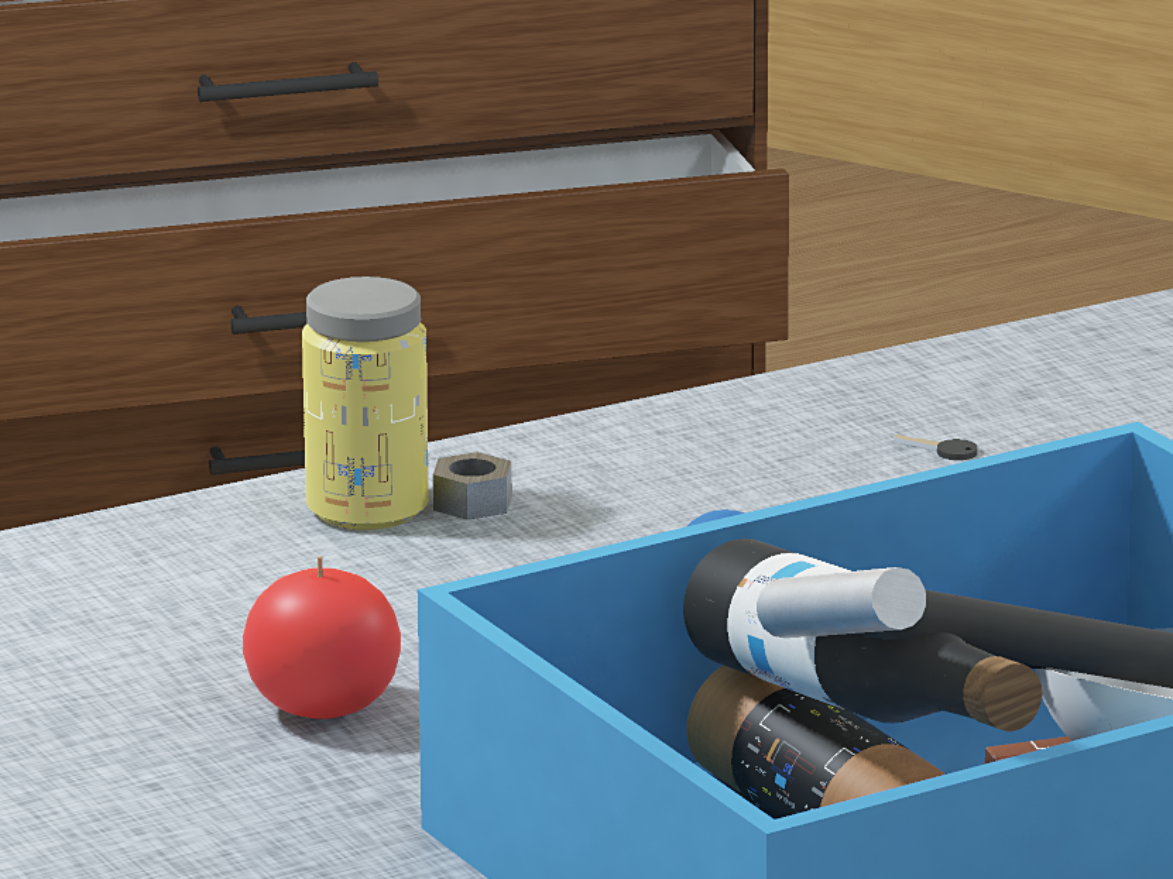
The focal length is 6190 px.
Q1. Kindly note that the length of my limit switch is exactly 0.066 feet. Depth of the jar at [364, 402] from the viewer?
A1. Somewhere near 10.3 feet.

